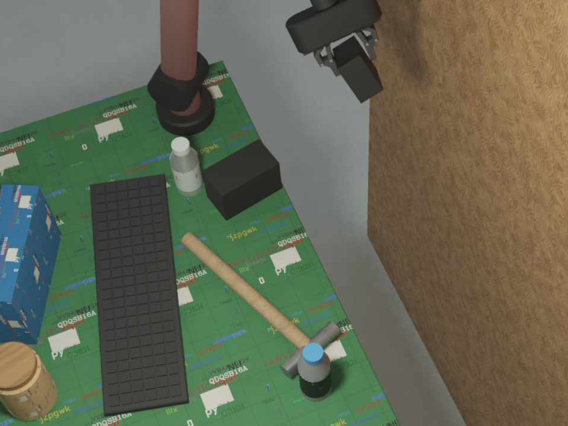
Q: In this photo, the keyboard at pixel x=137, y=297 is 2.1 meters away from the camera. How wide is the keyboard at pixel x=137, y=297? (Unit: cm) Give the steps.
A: Depth = 210.0 cm (your figure)
Edges: (96, 299), (176, 291)
Apparent size = √((176 - 96)² + (299 - 291)²) = 80 px
Focal length ≈ 1040 px
Actual size = depth · apparent size / focal length = 210.0 · 80 / 1040 = 16.2 cm
